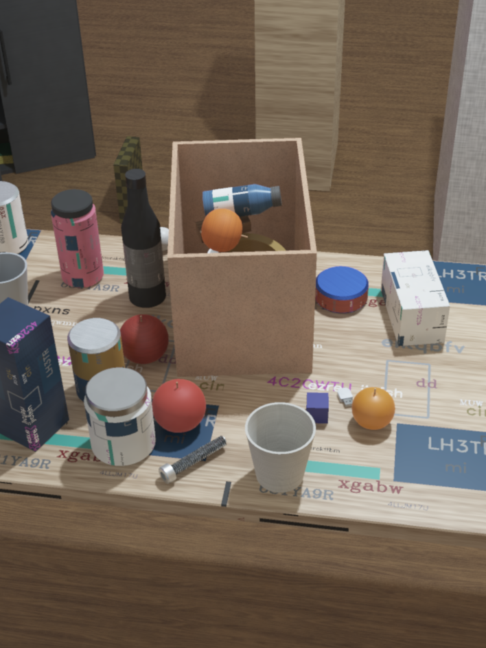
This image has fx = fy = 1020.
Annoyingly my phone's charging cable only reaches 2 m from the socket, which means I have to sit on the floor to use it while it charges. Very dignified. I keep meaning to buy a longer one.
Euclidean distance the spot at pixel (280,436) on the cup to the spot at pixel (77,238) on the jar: 0.5 m.
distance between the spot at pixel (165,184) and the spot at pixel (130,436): 2 m.
